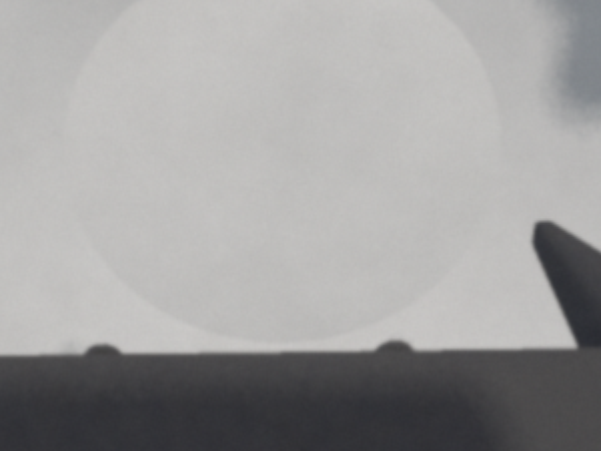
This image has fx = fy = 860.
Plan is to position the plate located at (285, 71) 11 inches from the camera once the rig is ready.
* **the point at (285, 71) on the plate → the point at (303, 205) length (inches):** 2
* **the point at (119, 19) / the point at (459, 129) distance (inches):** 4
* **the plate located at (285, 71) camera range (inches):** 10
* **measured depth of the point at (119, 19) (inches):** 10
